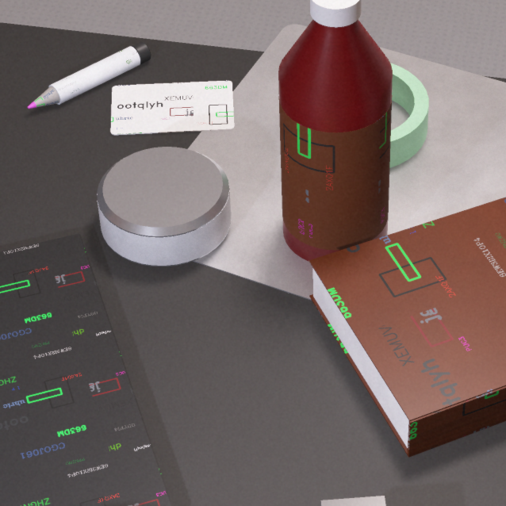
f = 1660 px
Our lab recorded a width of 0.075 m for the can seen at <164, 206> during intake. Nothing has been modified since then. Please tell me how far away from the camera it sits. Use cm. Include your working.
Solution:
Physical size ≈ 7.5 cm (your figure)
Edges: (99, 213), (229, 199)
Size in the image = sqrt((229 - 99)^2 + (213 - 199)^2) = 131 px
Distance from the camera = focal length * physical size / size in the image = 1660 * 7.5 / 131 = 95.0 cm
